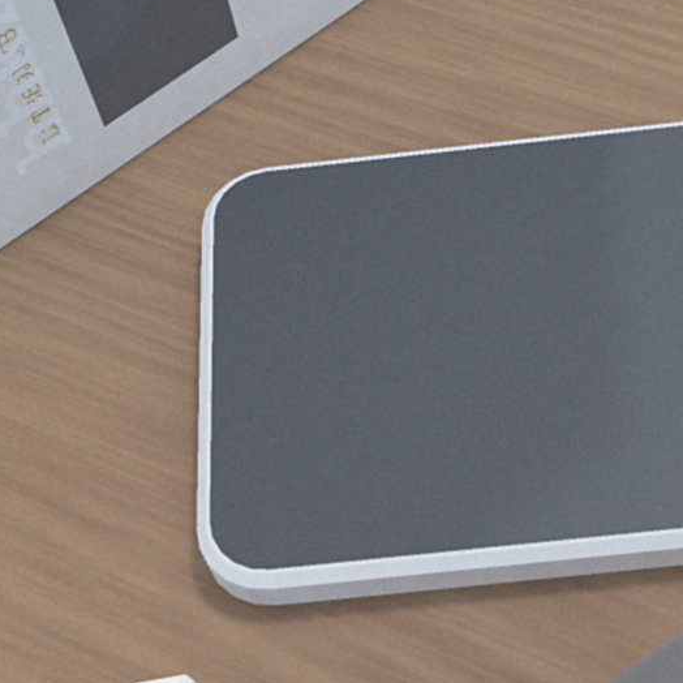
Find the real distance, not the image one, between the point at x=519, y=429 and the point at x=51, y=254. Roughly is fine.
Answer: 0.08 meters
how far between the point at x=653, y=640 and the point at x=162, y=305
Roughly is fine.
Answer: 0.09 meters
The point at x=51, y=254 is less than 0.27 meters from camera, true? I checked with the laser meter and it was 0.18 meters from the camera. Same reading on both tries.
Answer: yes
